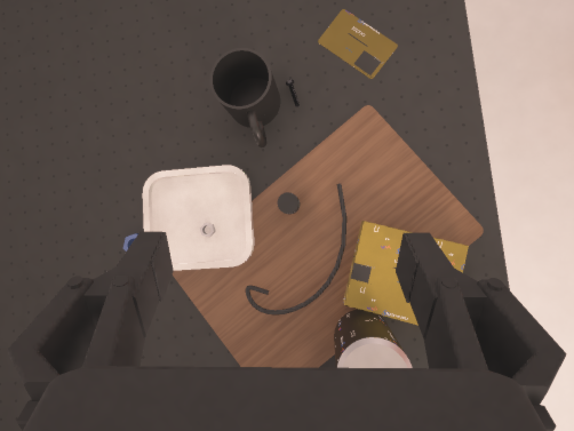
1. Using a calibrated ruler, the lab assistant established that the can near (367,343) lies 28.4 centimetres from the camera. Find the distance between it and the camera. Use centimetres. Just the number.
28.4
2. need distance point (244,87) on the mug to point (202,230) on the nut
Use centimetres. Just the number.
15.8
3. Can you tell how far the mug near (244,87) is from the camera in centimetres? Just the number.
40
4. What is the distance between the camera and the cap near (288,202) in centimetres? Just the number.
37
